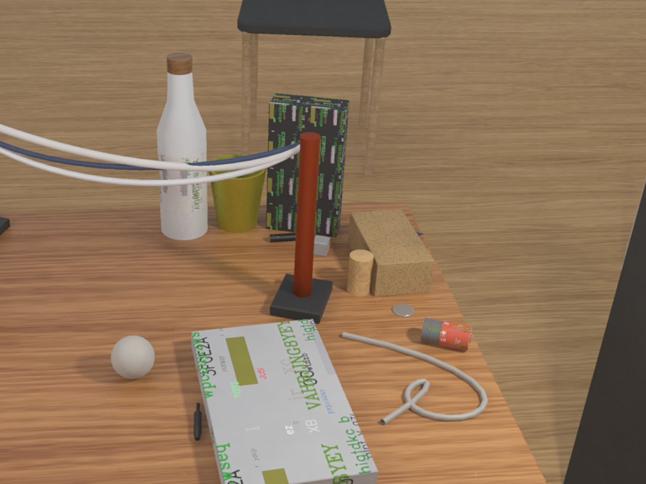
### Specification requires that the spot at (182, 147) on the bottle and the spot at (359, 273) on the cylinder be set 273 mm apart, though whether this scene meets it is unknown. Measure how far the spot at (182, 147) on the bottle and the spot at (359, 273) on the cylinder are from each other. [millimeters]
Approximately 261 mm

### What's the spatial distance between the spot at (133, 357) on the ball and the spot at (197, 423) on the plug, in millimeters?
Approximately 95 mm

